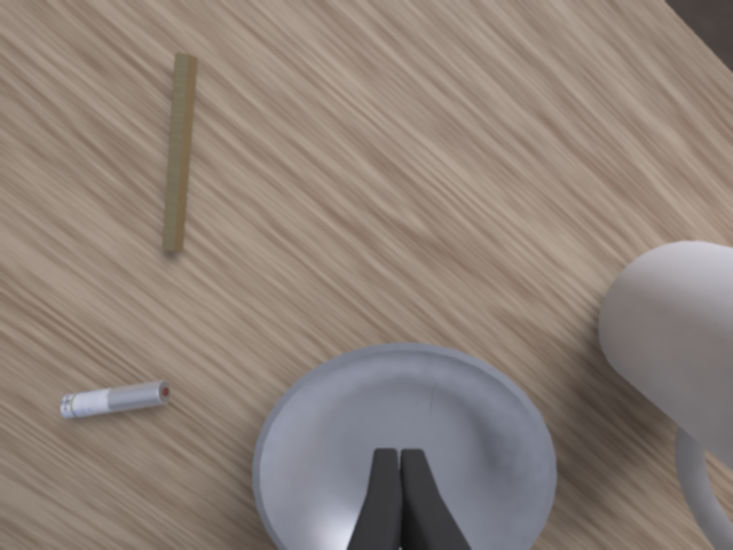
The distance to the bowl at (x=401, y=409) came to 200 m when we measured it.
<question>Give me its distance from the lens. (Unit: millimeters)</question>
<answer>About 200 millimetres, going by the photo. Is 200 m a typo?</answer>
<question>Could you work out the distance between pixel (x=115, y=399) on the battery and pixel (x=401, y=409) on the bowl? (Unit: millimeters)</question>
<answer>122 millimetres</answer>
